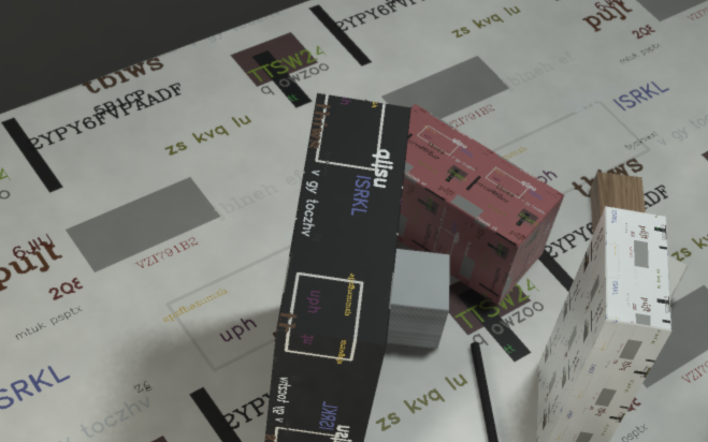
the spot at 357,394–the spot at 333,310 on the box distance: 2.3 inches
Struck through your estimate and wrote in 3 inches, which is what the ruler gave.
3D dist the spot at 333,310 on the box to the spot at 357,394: 3 inches
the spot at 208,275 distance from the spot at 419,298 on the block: 8.6 inches
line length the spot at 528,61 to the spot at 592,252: 19.3 inches
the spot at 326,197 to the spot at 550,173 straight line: 19.9 inches
